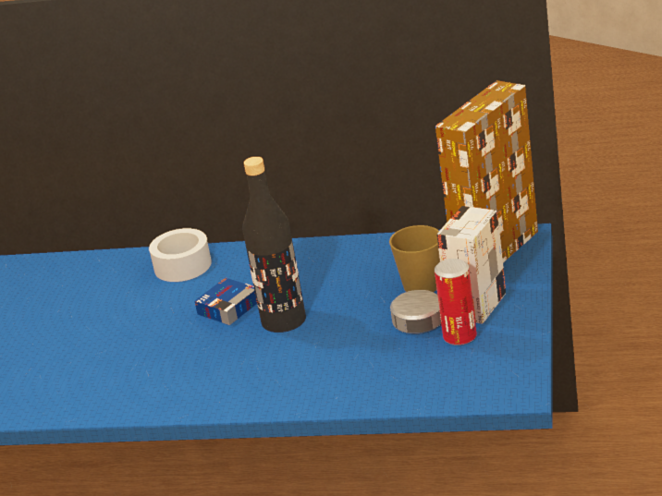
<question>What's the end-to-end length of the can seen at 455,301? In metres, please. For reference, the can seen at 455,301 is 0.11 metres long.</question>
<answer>0.11 metres</answer>
